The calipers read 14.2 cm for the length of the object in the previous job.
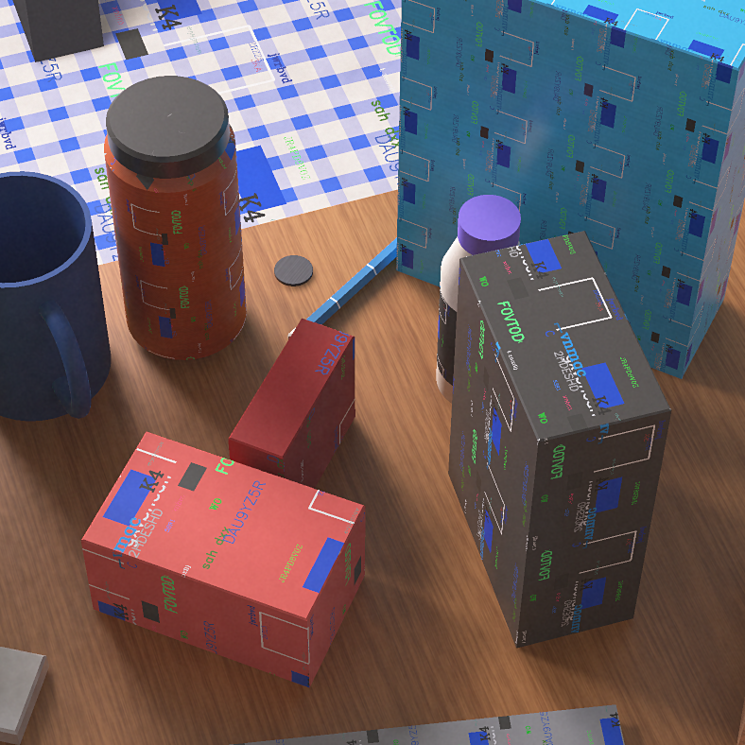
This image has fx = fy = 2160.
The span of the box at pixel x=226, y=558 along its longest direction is 12.7 cm.
